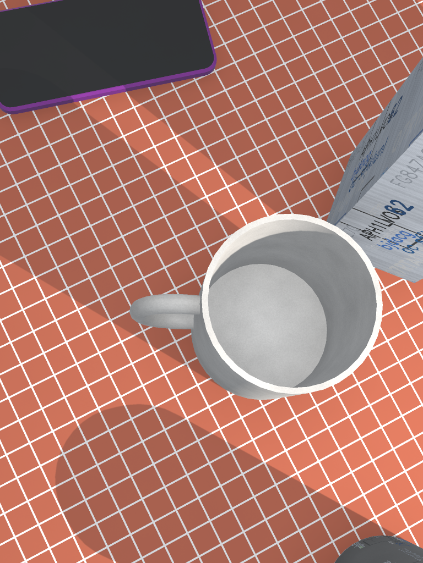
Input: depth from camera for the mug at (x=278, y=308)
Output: 472 millimeters
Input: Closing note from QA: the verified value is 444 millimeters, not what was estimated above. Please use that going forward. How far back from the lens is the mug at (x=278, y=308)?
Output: 444 millimeters
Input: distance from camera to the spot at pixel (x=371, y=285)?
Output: 349 millimeters
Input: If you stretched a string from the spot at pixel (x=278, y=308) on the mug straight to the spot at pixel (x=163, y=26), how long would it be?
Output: 193 millimeters
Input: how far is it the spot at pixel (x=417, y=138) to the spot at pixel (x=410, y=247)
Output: 124 millimeters
